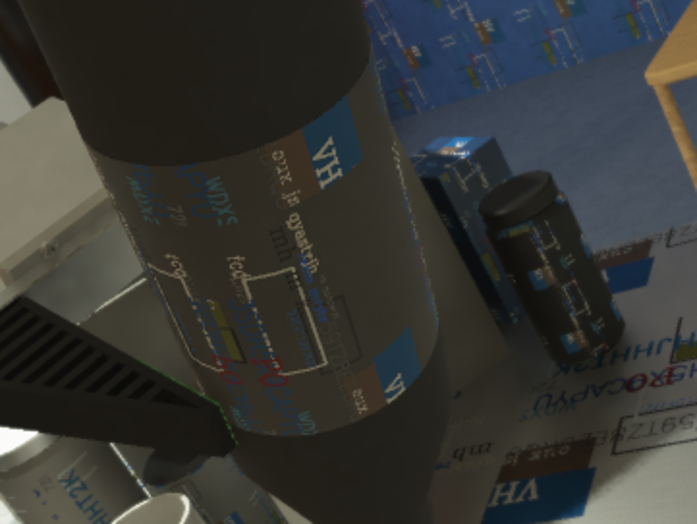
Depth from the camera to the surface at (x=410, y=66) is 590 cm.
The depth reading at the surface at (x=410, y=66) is 590 cm.
